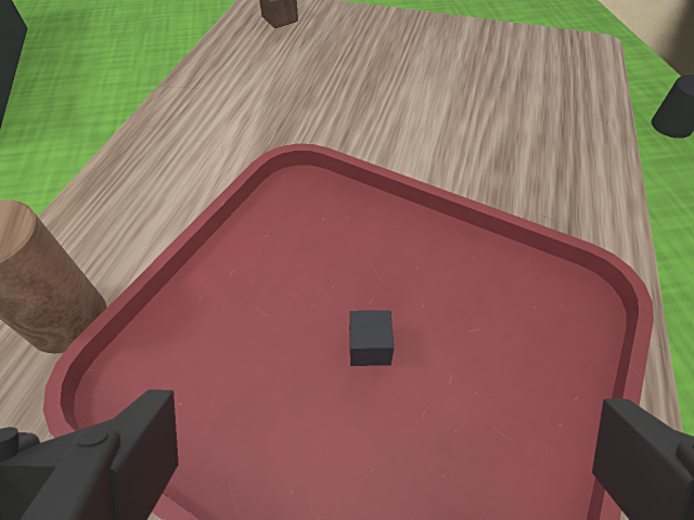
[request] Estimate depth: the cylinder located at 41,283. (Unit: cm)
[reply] I'd say 17.4 cm.
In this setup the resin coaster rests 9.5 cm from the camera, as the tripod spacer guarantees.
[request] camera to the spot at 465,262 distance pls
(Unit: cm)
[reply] It's about 23.2 cm away.
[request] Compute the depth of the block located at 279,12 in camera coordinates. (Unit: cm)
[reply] Somewhere near 37.2 cm.
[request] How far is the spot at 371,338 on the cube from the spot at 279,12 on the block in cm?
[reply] I'd say 30.5 cm.
